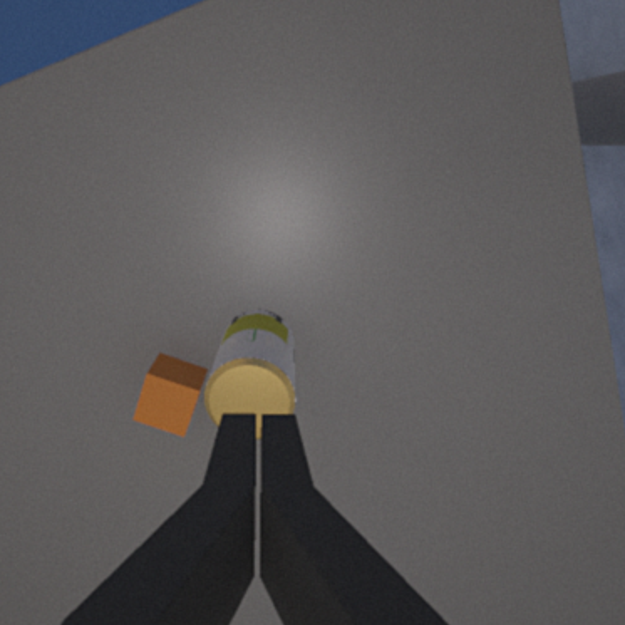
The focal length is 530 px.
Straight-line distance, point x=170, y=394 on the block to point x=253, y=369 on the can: 122 mm.
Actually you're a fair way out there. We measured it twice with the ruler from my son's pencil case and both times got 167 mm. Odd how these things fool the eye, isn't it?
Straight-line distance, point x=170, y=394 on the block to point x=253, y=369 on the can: 167 mm.
